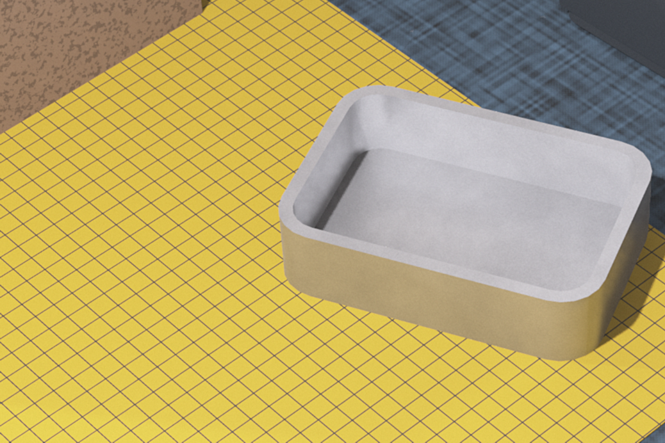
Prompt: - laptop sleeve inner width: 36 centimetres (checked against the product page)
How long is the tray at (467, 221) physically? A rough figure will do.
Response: 14 centimetres

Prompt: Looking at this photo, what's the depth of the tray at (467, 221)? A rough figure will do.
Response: 99 centimetres

